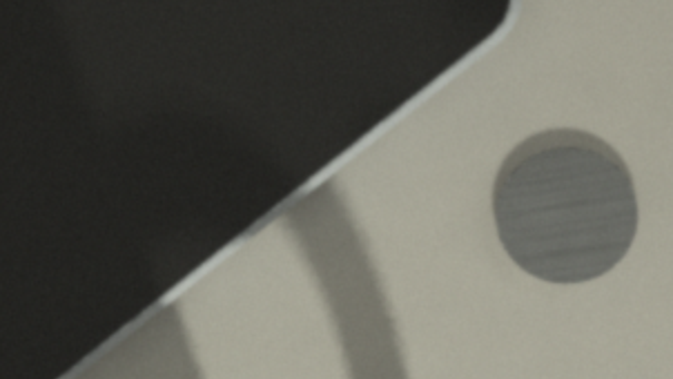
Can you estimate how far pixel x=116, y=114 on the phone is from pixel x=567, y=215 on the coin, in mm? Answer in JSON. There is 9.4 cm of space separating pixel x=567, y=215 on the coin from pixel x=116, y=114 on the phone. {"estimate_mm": 94}
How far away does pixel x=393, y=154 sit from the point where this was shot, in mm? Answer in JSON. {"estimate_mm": 301}
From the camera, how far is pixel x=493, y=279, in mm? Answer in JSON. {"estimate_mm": 302}
